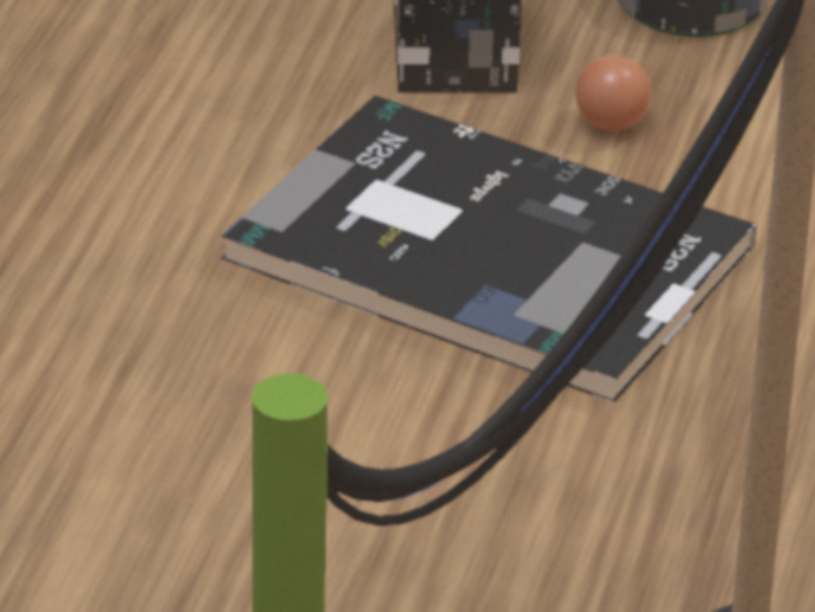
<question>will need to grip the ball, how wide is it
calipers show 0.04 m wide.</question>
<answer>0.04 m.</answer>
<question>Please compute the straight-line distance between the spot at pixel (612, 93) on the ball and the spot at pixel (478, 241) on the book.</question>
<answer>~0.14 m.</answer>
